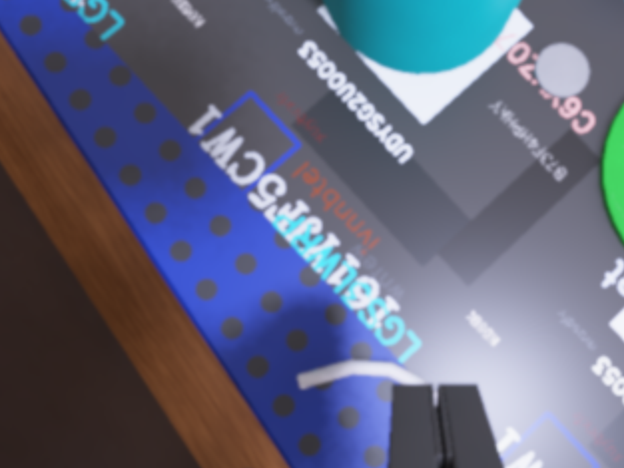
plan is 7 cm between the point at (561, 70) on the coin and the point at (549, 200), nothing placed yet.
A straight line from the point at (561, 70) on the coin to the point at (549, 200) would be 5 cm long.
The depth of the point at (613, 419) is 18 cm.
